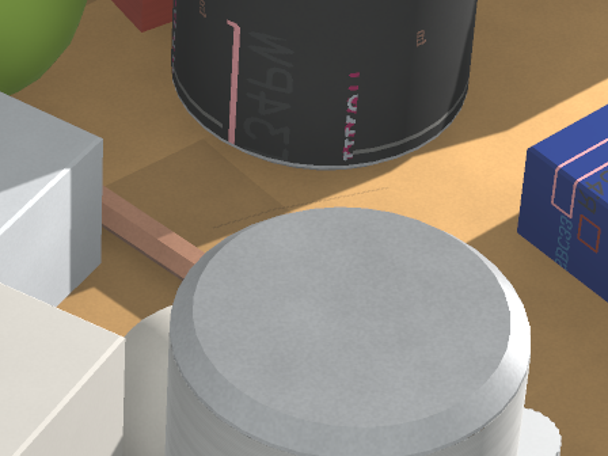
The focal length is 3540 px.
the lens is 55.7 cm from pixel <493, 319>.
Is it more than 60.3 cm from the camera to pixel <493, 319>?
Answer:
No
